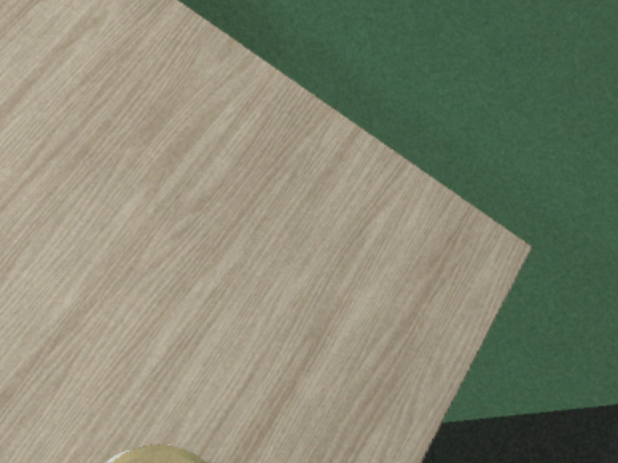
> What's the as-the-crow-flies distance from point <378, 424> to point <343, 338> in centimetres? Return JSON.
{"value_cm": 6.3}
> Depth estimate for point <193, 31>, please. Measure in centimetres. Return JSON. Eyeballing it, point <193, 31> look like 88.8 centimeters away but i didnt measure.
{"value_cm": 53.8}
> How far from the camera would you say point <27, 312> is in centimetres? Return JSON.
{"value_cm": 43.5}
